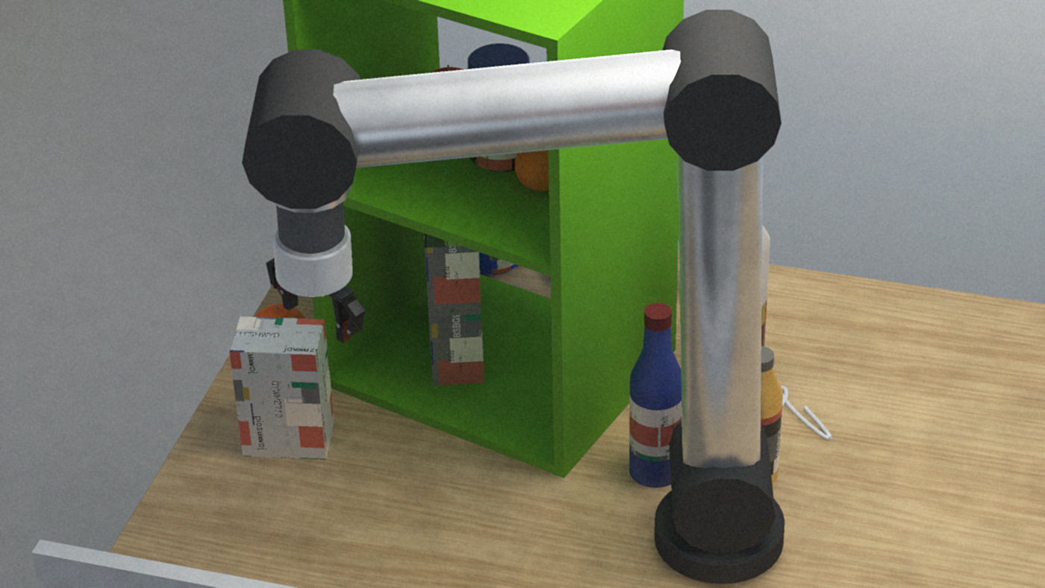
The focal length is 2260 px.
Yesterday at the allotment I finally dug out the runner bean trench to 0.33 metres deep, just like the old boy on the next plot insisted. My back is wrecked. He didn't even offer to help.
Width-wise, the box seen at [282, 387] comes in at 0.11 metres.
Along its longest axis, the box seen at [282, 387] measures 0.17 metres.
